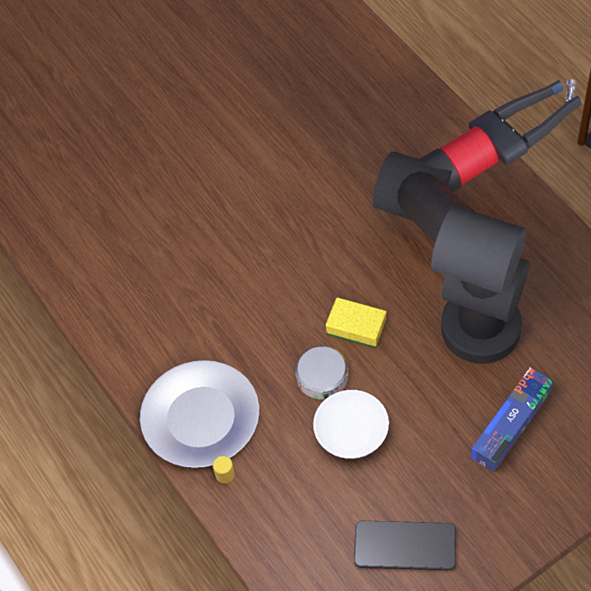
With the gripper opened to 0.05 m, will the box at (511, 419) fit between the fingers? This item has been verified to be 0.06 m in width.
no
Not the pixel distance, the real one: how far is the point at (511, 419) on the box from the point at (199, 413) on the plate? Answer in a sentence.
The point at (511, 419) on the box and the point at (199, 413) on the plate are 0.63 m apart.
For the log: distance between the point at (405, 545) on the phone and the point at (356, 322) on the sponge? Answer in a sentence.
A straight line from the point at (405, 545) on the phone to the point at (356, 322) on the sponge would be 0.48 m long.
